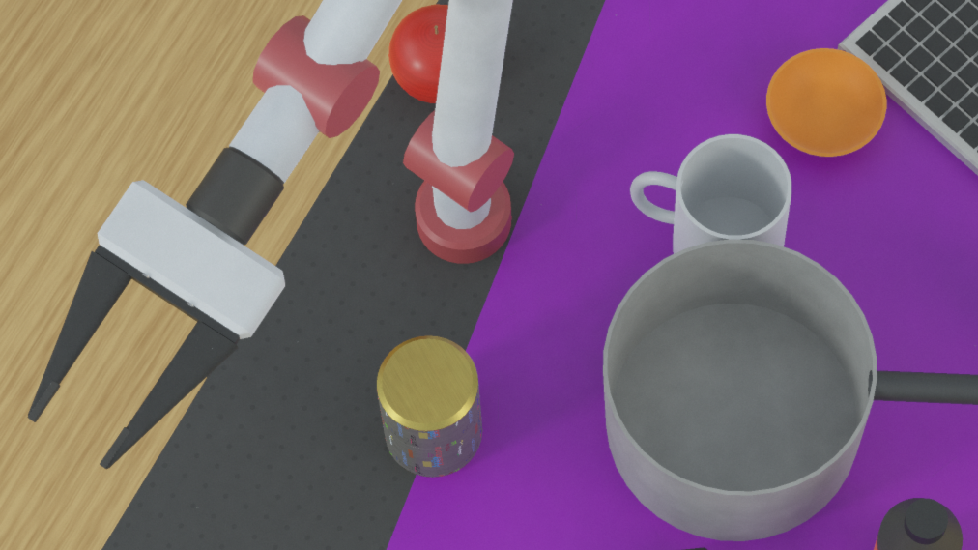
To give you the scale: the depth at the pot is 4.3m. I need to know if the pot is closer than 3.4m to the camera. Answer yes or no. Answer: no
